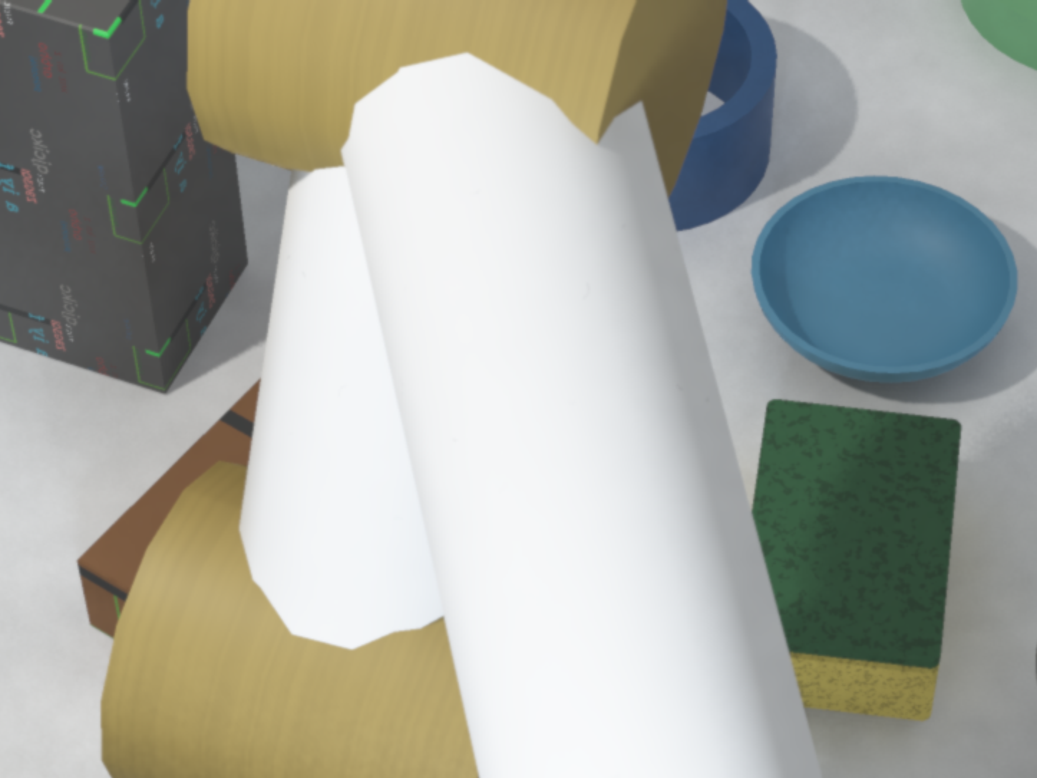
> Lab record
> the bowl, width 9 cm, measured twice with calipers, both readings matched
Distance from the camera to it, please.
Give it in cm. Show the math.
Physical size: about 9.0 cm (your figure)
Edges: (752, 279), (1017, 279)
Apparent size = 1017 - 752 = 265 px
Focal length: about 3110 px
Distance = focal length * physical size / apparent size = 3110 * 9.0 / 265 = 105.6 cm
